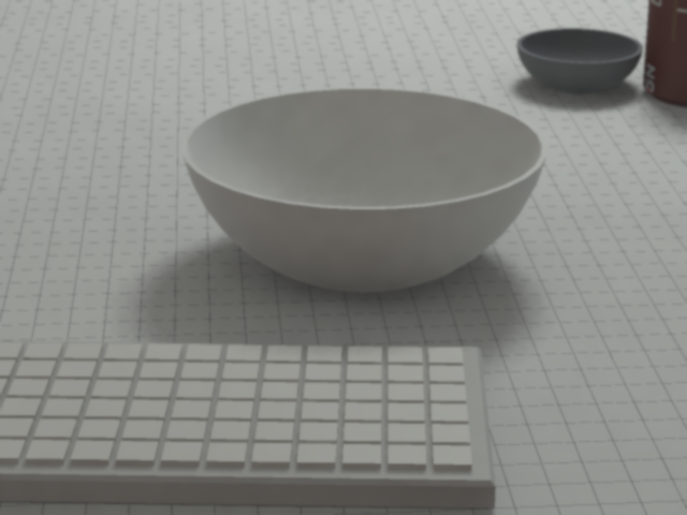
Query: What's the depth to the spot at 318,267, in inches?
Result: 35.4 inches
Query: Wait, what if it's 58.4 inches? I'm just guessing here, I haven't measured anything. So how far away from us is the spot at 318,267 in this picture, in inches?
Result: 35.4 inches
